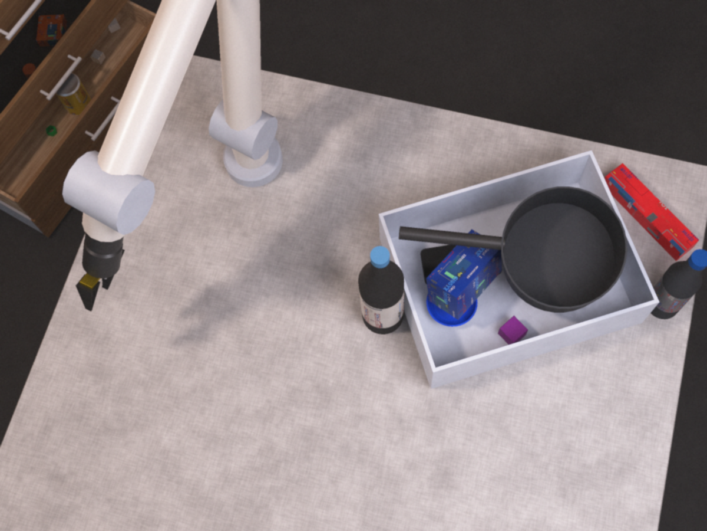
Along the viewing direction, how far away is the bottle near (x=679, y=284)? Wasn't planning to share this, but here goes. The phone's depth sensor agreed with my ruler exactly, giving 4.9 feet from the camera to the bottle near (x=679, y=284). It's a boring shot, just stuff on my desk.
4.9 feet
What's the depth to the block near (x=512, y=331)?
5.2 feet
